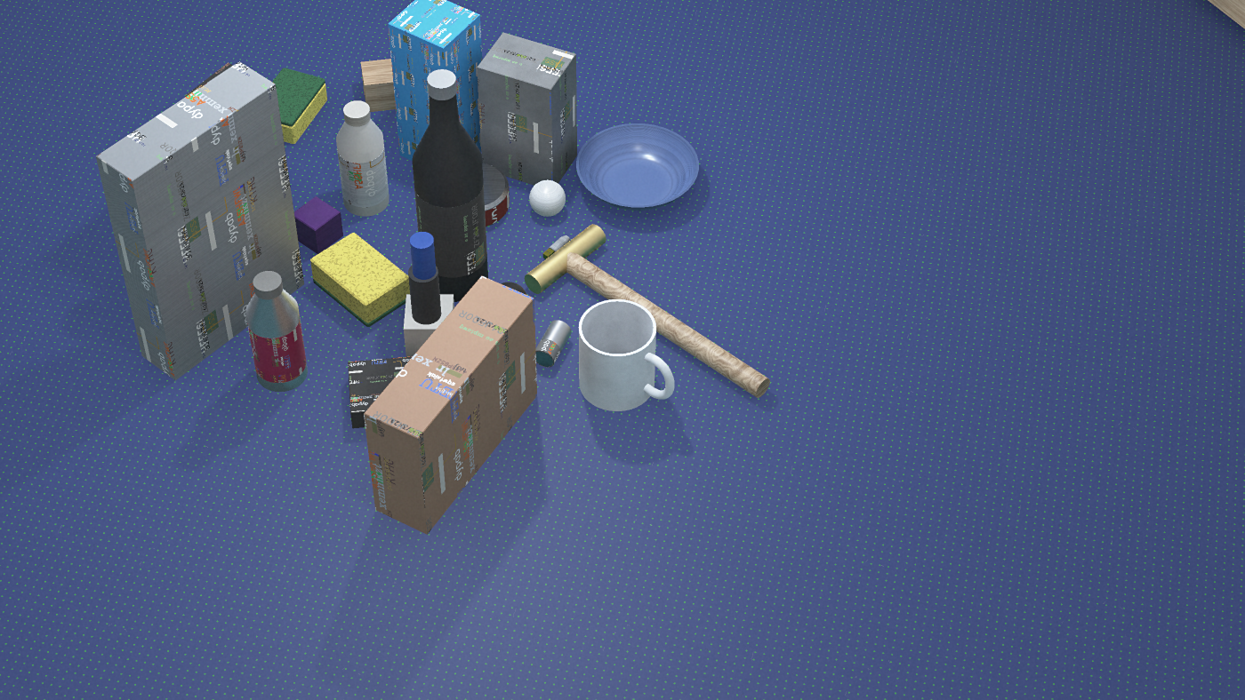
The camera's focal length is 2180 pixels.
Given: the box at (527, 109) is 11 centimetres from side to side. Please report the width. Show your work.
True size = 11.0 cm (from the question)
So the width is 11.0 cm.
